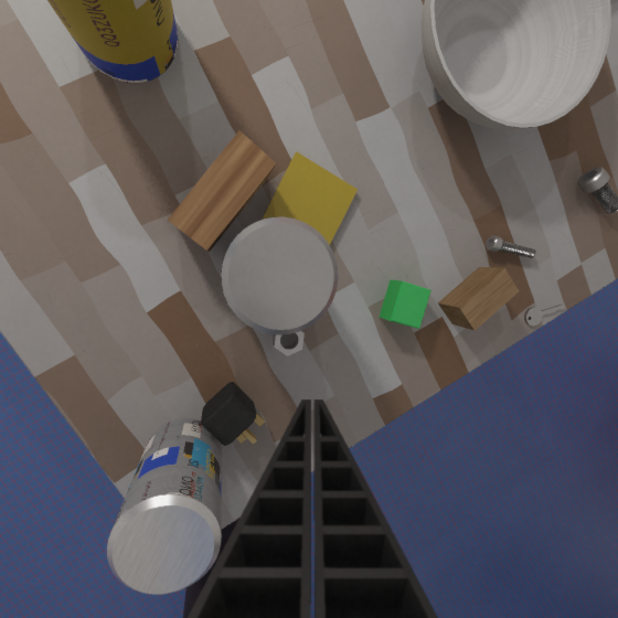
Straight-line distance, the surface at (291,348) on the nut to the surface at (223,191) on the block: 0.147 meters.
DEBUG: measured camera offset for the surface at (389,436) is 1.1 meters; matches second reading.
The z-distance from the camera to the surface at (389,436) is 1.1 meters.
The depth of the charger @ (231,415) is 0.3 meters.
